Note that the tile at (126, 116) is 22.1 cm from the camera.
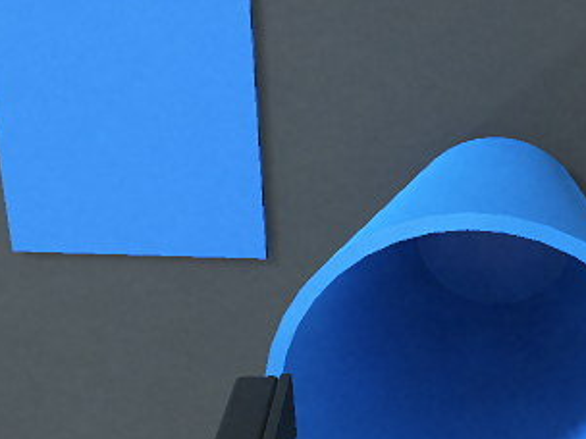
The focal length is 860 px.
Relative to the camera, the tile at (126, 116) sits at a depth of 22.1 cm.
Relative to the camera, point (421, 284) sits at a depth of 20.4 cm.
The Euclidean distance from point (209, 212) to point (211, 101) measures 2.9 cm.
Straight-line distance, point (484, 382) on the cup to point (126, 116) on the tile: 10.9 cm.
